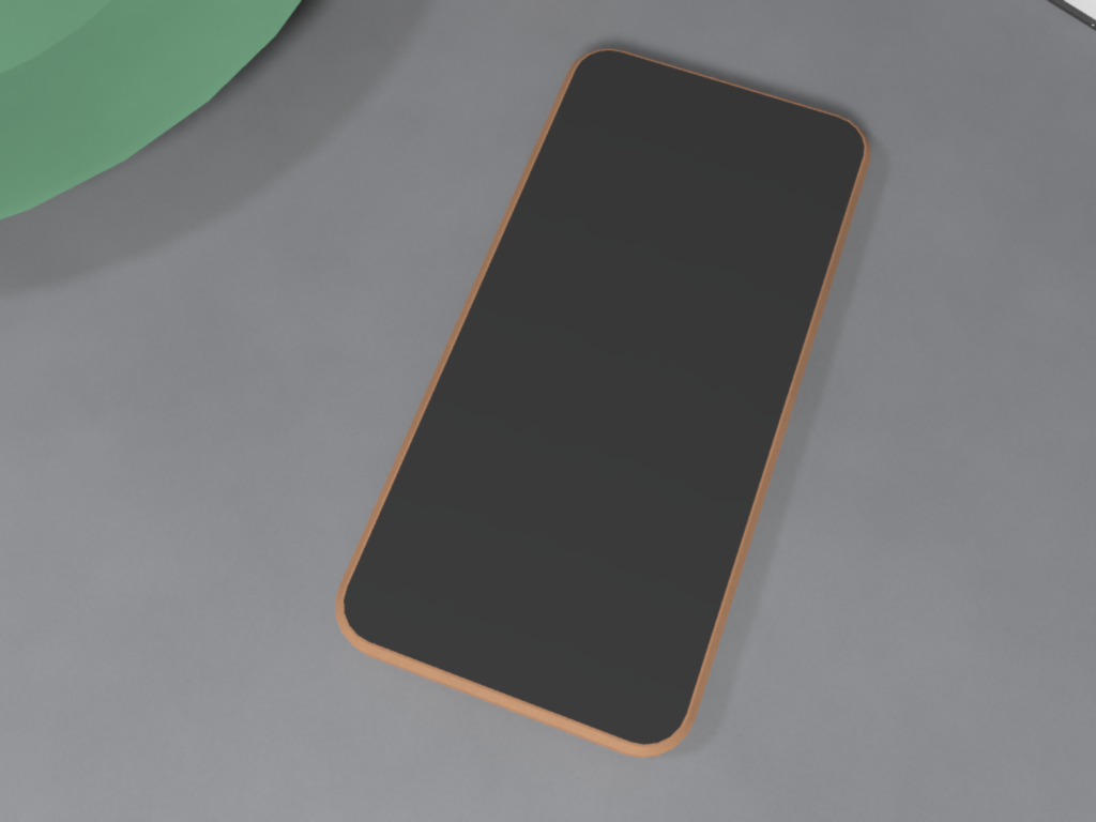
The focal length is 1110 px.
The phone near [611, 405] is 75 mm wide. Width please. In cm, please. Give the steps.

Real size ~ 7.5 cm (as stated)
There's nothing to calculate: the width is 7.5 cm.
